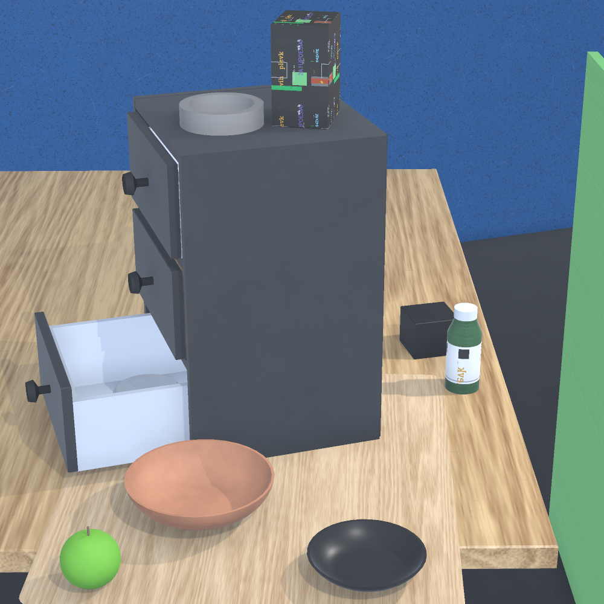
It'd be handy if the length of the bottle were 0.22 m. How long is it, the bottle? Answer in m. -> around 0.12 m
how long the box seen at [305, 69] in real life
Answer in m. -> around 0.13 m
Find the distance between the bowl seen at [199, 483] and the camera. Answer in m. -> around 1.55 m
